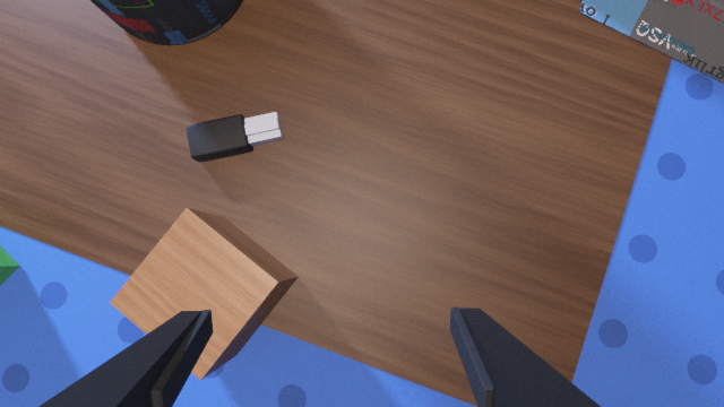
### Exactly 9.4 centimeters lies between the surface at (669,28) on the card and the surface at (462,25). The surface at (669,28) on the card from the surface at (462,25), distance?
9.4 centimeters

